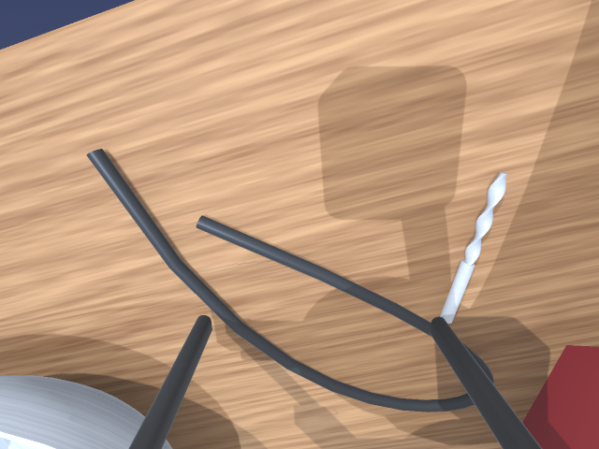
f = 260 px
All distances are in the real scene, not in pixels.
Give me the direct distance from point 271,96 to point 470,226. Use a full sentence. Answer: The direct distance between point 271,96 and point 470,226 works out to 0.087 m.
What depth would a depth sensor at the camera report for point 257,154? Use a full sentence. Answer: Measured from the camera, point 257,154 is 0.092 m away.
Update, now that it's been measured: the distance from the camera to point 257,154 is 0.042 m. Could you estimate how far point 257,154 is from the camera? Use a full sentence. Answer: The depth of point 257,154 is 0.042 m.
